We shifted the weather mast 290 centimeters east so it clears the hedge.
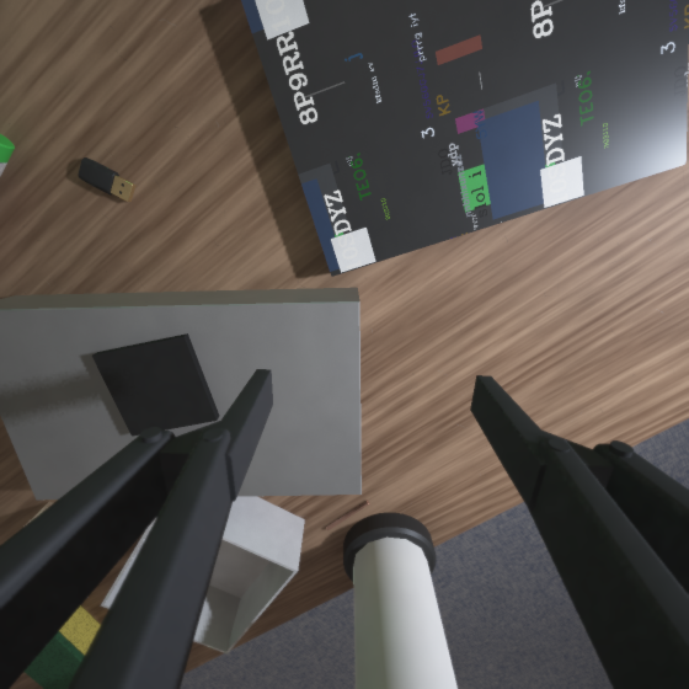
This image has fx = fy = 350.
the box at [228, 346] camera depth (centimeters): 23.2
